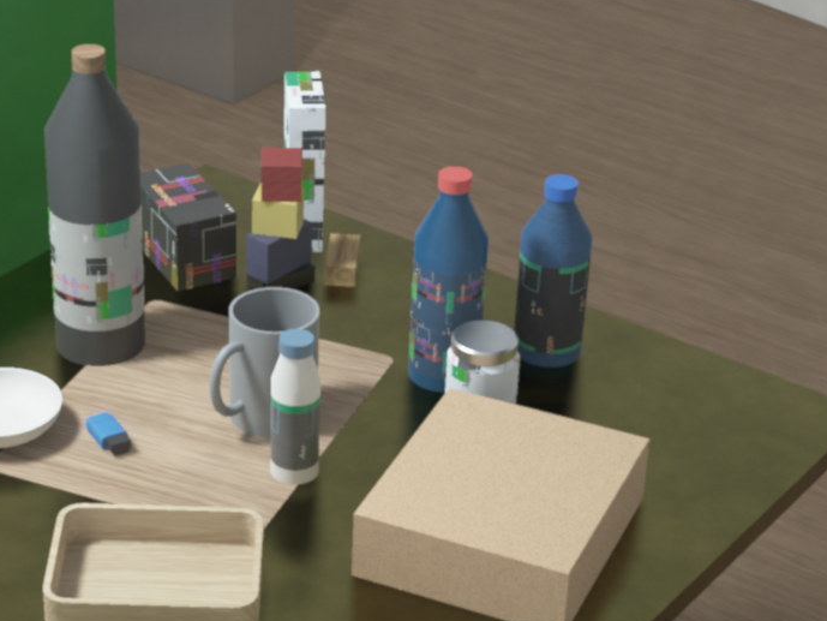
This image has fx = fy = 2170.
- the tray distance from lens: 1.83 metres.
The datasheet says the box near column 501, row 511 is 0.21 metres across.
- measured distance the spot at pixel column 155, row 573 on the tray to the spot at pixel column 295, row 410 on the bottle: 0.2 metres.
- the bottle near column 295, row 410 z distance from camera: 1.95 metres.
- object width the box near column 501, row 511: 0.21 metres.
